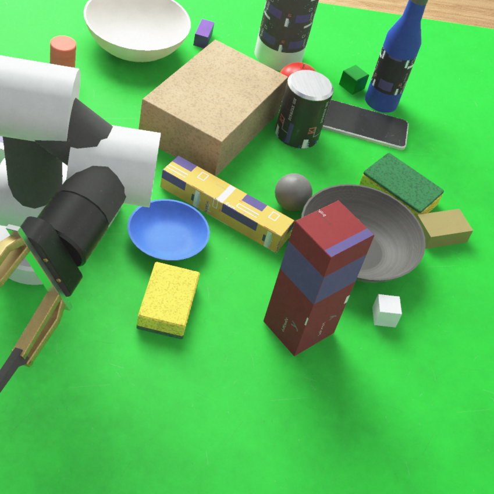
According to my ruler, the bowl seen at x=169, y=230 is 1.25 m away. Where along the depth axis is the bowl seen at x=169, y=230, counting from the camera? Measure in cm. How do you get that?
Depth = 125.0 cm (your figure)
There's nothing to calculate: the depth is 125.0 cm.
